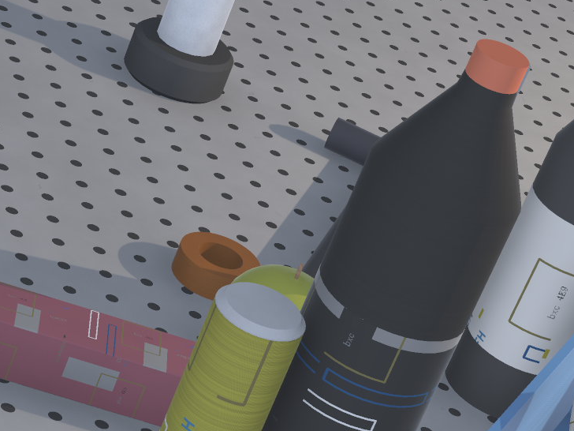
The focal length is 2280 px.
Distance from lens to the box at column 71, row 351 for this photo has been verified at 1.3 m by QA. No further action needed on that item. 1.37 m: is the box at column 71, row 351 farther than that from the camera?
no
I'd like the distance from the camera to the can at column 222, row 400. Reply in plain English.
The camera sees the can at column 222, row 400 at a depth of 1.22 m.
